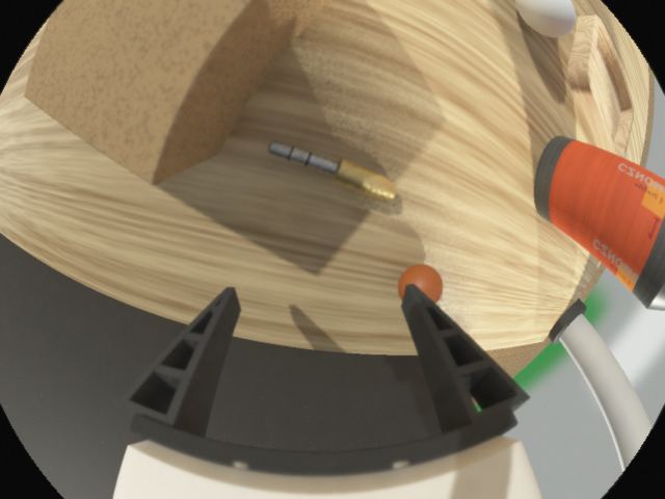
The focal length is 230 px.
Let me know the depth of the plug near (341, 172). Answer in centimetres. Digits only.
8.8
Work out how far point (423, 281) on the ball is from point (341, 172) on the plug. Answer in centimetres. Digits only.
6.8
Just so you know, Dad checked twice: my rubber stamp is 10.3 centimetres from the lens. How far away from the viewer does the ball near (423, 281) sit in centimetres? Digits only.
11
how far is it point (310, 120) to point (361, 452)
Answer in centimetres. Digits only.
11.1
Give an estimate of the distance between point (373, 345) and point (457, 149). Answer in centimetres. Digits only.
15.1
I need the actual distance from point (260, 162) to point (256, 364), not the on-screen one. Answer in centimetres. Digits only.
36.4
